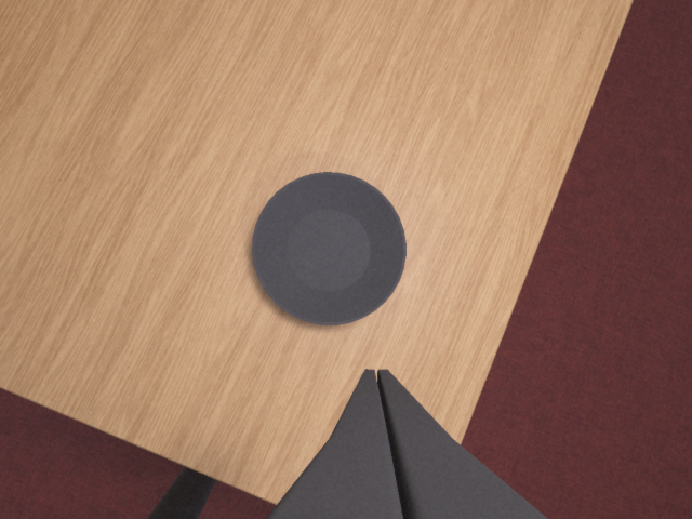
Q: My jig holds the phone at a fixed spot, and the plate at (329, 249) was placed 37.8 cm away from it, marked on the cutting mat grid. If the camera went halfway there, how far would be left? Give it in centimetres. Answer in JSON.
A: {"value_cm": 18.9}
